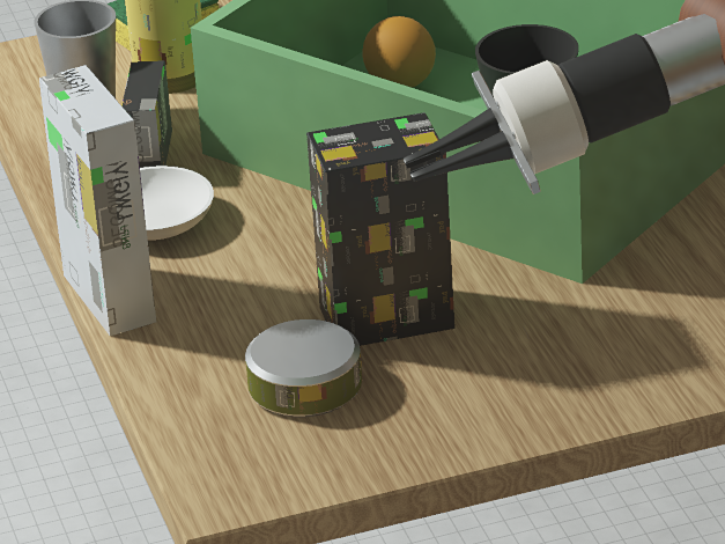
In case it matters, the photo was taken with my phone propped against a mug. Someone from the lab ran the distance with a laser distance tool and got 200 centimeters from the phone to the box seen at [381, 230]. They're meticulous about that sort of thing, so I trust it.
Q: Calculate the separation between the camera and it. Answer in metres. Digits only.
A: 2
